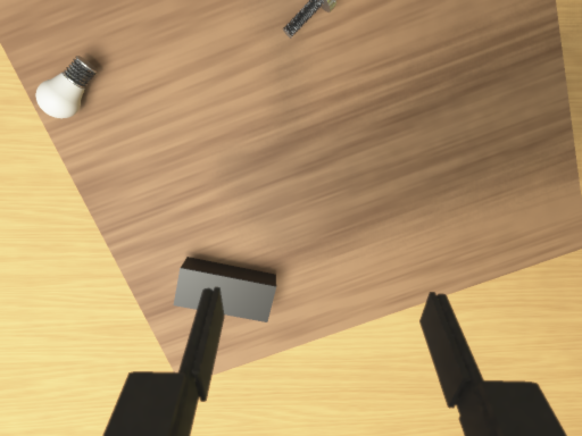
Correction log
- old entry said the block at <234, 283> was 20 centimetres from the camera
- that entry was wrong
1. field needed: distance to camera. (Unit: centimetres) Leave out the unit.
24.9
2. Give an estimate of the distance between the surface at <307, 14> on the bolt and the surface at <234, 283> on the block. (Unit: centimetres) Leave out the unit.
18.1
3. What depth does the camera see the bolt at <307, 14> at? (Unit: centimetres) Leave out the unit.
21.7
